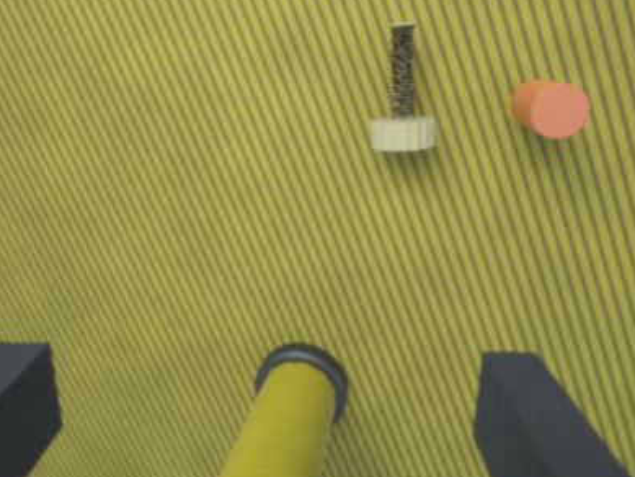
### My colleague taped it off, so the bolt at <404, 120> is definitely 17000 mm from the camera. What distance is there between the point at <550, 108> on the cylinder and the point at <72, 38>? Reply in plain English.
roughly 391 mm

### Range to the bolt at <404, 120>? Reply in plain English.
It looks closer to 365 mm, so I'd double-check that 17000 mm.

